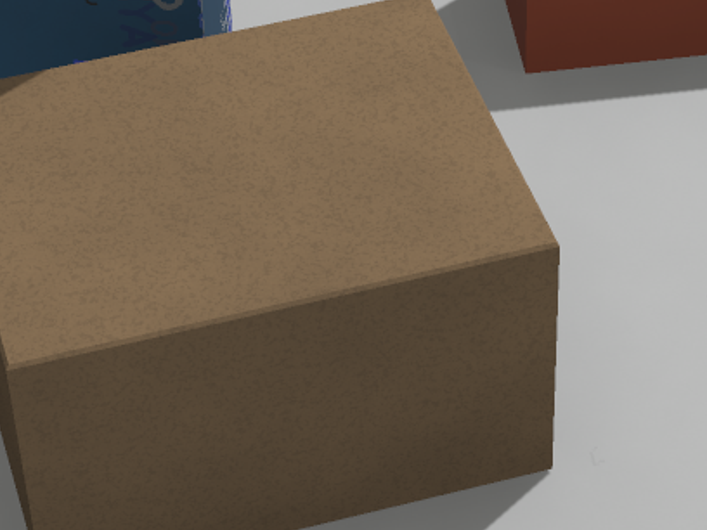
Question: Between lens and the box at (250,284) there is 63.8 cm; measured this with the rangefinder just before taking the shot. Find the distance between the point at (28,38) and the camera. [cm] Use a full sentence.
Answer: Relative to the camera, the point at (28,38) sits at a depth of 74.5 cm.

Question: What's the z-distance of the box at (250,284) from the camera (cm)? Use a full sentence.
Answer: The camera is separated from the box at (250,284) by 63.8 cm.

